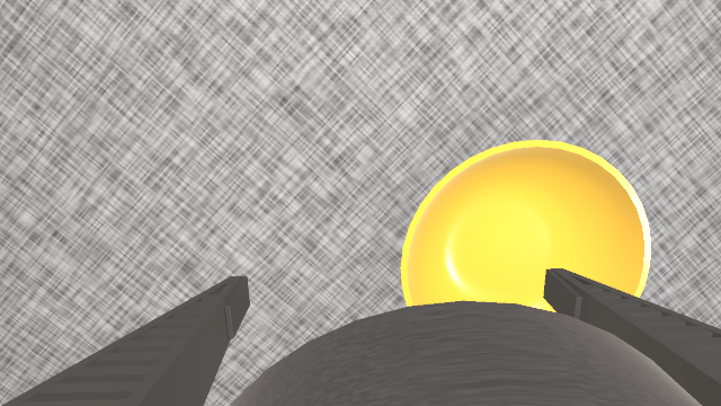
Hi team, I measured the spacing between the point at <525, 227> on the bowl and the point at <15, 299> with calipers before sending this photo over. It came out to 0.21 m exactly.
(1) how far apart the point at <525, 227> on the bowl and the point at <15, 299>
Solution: 0.21 m
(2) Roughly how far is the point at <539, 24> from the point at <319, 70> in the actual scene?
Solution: roughly 0.083 m
